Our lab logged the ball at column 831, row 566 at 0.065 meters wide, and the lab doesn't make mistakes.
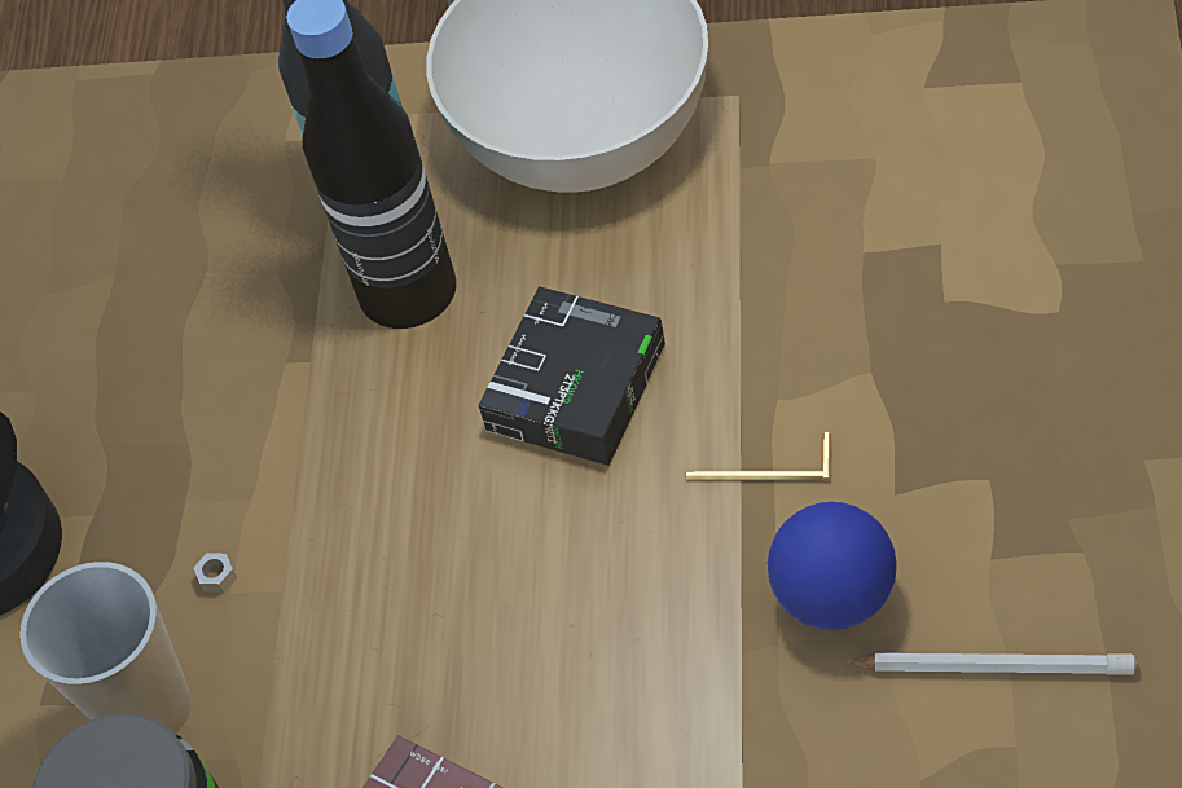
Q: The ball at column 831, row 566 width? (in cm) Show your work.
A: Physical size = 6.5 cm (your figure)
Answer: 6.5 cm
